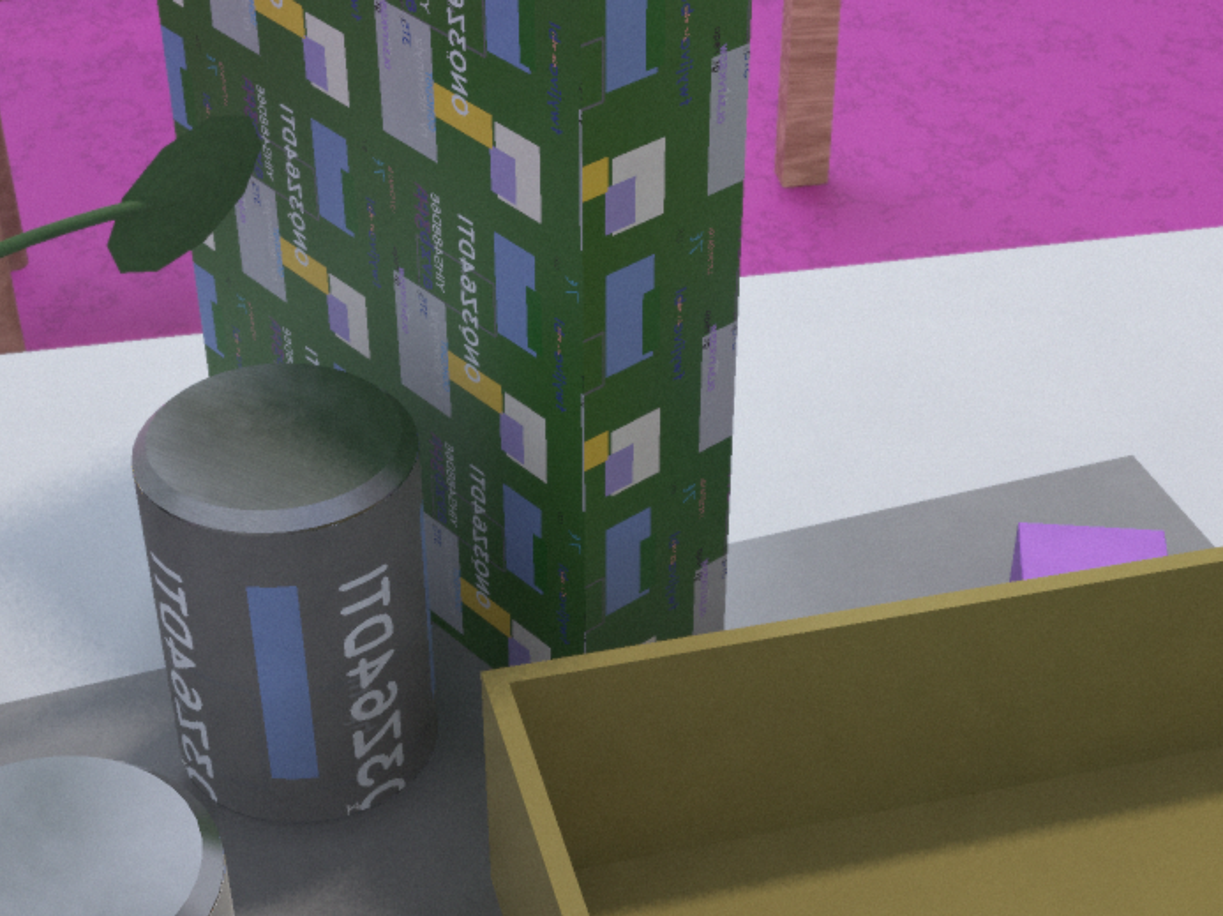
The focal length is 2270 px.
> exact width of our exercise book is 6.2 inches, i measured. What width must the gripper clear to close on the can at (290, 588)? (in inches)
2.8
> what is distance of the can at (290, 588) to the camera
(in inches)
22.7
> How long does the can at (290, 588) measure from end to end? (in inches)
5
